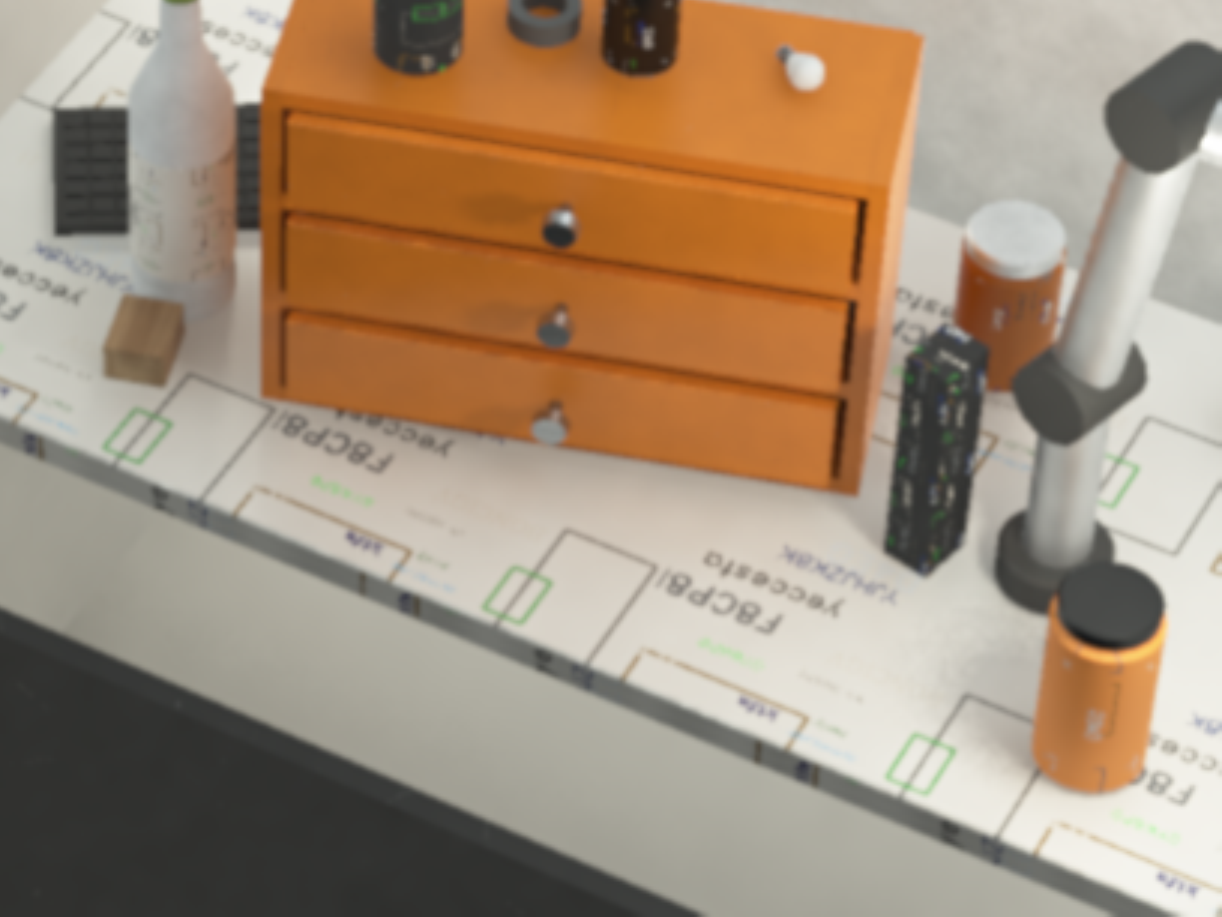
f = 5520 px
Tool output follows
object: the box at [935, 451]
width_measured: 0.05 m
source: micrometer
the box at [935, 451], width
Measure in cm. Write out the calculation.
Physical size = 5.0 cm, as given
So the width is 5.0 cm.
